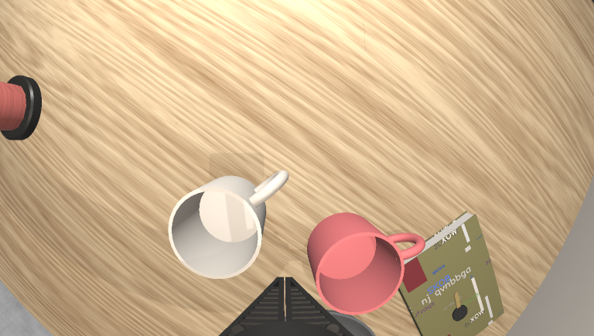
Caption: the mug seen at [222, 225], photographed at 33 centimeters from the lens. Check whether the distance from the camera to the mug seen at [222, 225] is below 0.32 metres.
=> no
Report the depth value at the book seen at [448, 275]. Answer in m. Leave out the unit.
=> 0.335
